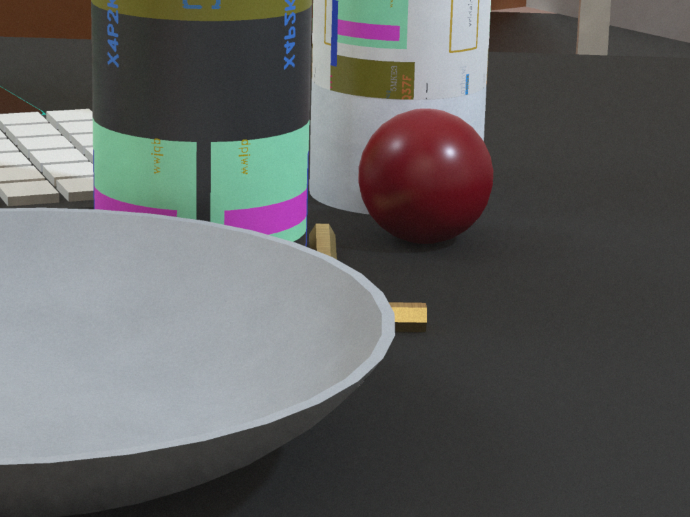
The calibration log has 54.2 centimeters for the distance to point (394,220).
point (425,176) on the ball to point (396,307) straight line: 6.5 centimeters
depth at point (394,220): 54.2 centimeters
